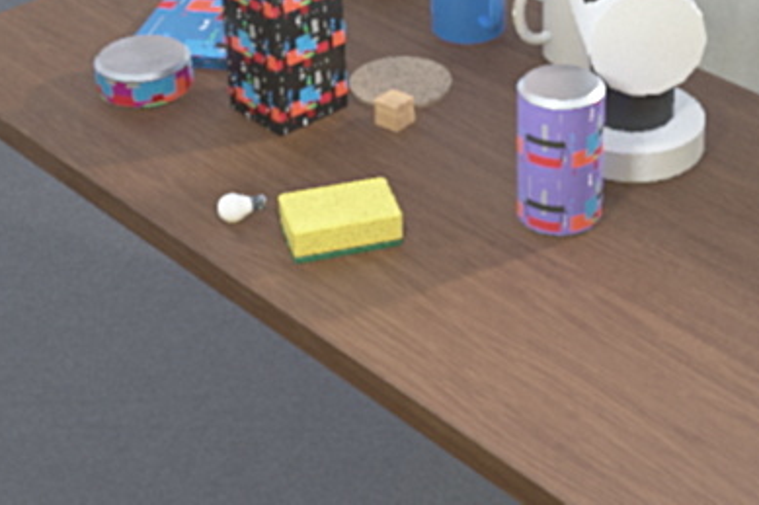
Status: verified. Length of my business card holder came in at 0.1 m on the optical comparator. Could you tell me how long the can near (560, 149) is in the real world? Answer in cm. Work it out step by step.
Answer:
Distance ~ 130.2 cm
Edges: (560, 65), (560, 236)
Apparent size = 236 - 65 = 171 px
Focal length ~ 1680 px
True size = distance * apparent size / focal length = 130.2 * 171 / 1680 = 13.3 cm
